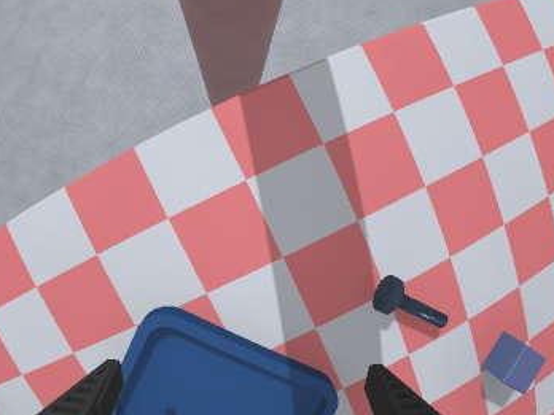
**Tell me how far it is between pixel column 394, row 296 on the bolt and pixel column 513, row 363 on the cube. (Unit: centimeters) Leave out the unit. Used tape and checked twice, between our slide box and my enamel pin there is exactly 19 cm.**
9.3

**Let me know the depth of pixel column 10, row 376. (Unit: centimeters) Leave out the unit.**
18

